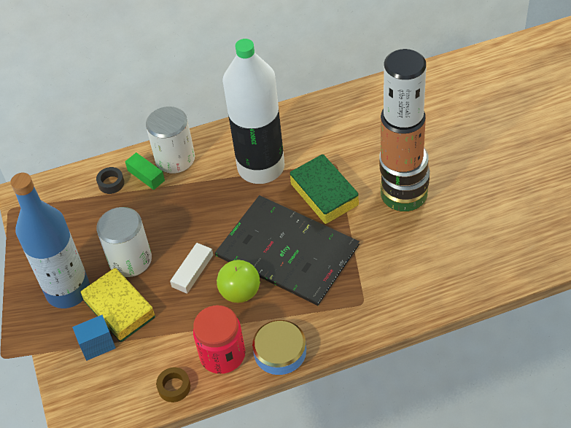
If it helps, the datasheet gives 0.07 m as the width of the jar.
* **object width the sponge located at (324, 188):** 0.08 m
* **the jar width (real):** 0.07 m
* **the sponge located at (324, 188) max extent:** 0.12 m
